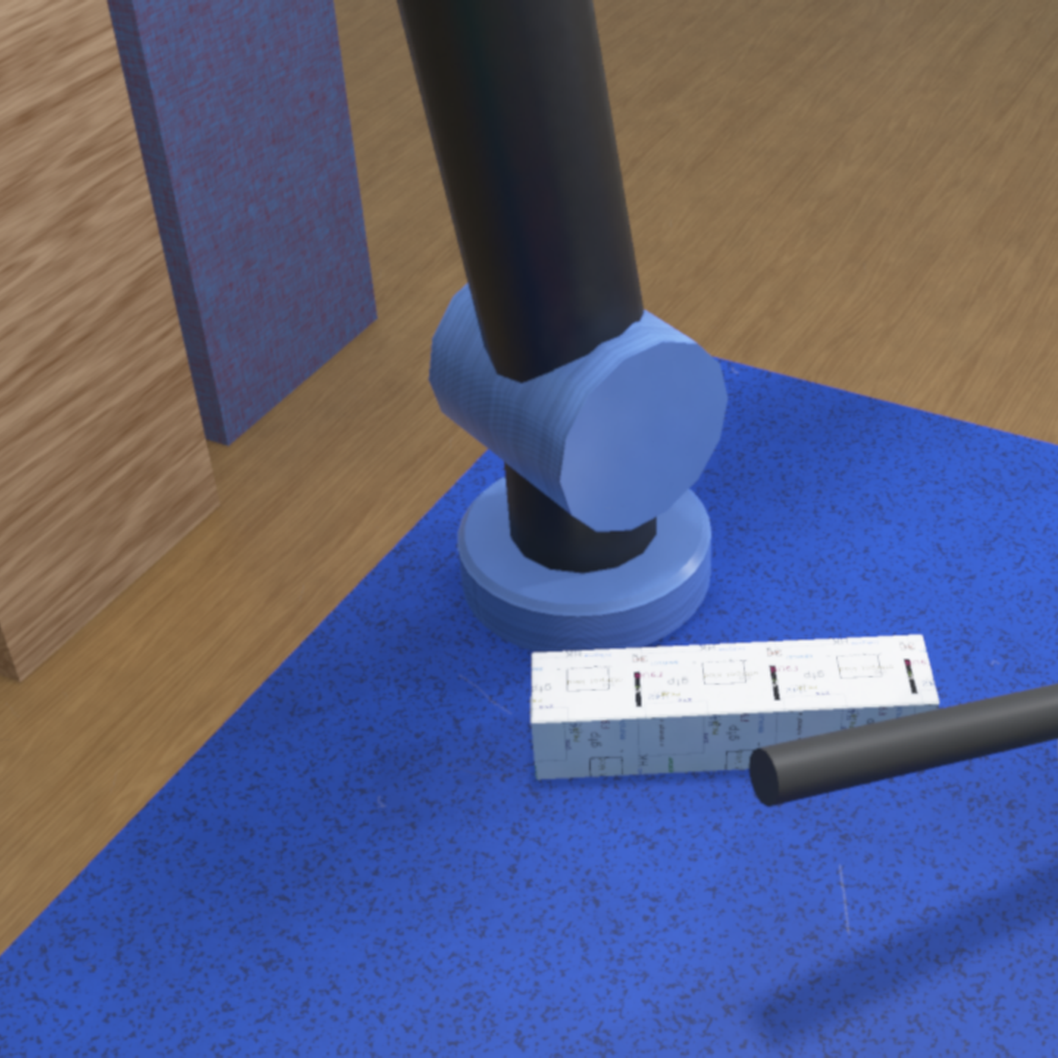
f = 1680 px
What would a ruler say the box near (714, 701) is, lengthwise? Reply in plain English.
Roughly 18 cm.
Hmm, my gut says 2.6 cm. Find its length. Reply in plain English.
Approximately 18 cm.
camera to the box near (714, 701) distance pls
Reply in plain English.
Looks like 74.9 cm.
